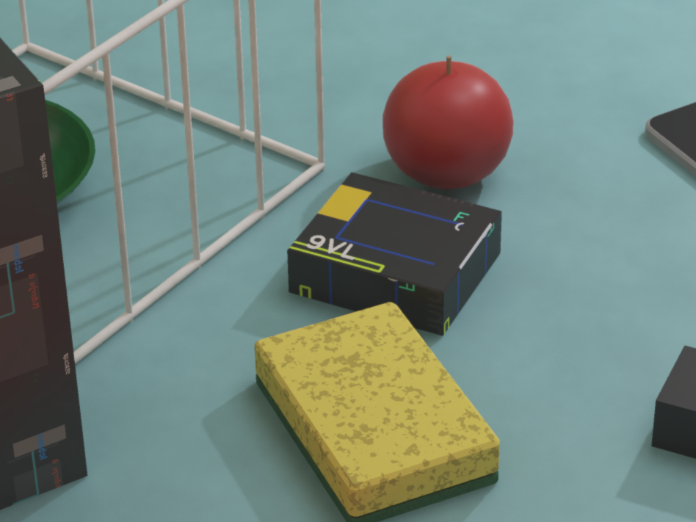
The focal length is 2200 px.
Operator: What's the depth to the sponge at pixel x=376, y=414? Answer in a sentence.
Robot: The depth is 980 mm.
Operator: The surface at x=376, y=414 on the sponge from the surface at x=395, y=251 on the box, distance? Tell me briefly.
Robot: Straight line: 118 mm.
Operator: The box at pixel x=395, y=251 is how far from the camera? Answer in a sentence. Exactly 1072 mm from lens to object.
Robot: The camera is 1072 mm from the box at pixel x=395, y=251.
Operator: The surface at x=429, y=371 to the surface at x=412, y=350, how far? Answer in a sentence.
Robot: I get 17 mm.
